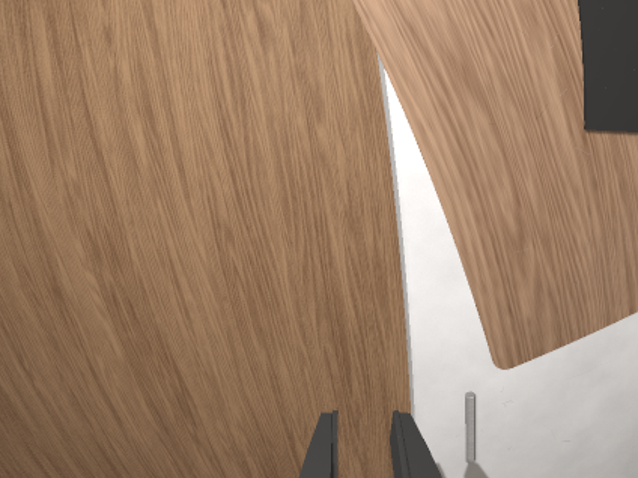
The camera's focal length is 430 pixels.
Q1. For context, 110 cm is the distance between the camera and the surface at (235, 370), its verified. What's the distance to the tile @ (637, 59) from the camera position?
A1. That's 20.6 cm.

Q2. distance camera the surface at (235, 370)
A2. The camera is 110 cm from the surface at (235, 370).

